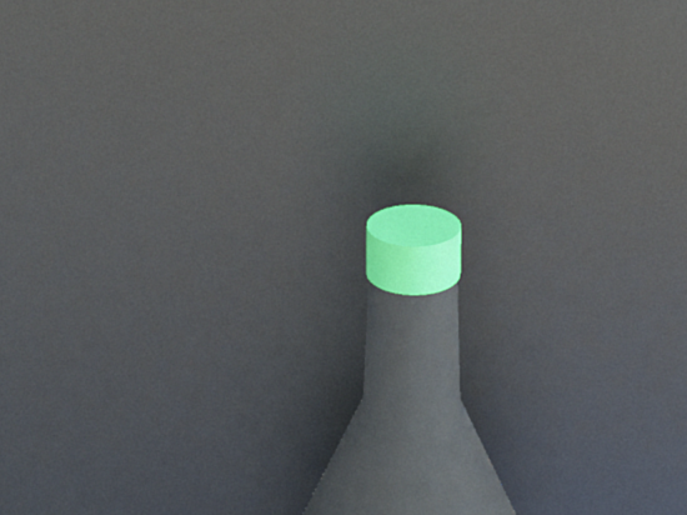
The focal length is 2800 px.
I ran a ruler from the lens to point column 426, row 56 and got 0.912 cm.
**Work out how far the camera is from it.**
Roughly 0.912 m. The 0.912 cm figure must have the wrong number or unit.

